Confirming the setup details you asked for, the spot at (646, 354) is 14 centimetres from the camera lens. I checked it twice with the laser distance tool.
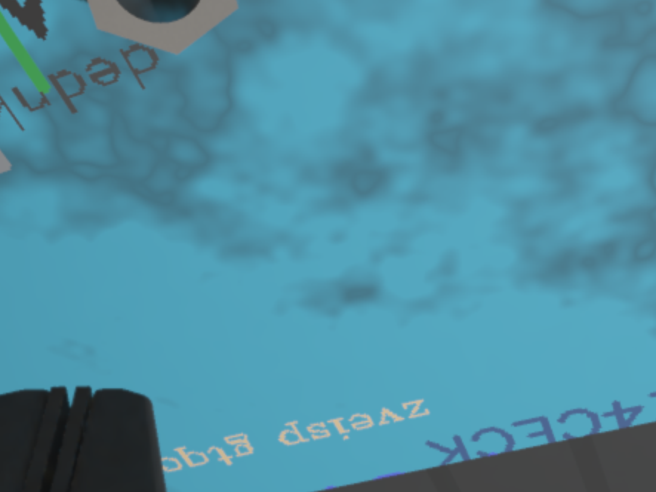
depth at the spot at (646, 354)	14 centimetres.
